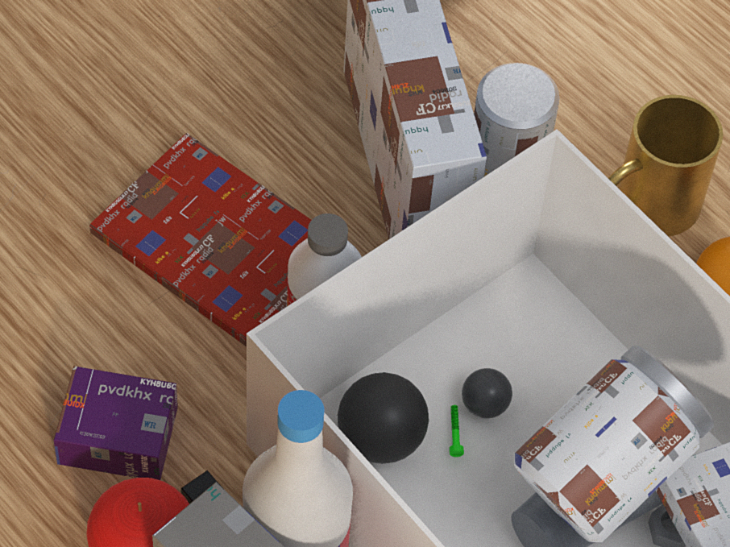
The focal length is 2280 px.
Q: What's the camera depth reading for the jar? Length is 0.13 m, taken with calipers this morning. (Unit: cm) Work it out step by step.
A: Physical size = 13.0 cm (as stated)
Endpoints: (549, 506), (679, 379)
Size in the image = √((679 − 549)² + (506 − 379)²) = 182 px
Depth = focal length × physical size ÷ size in the image = 2280 × 13.0 ÷ 182 = 162.9 cm
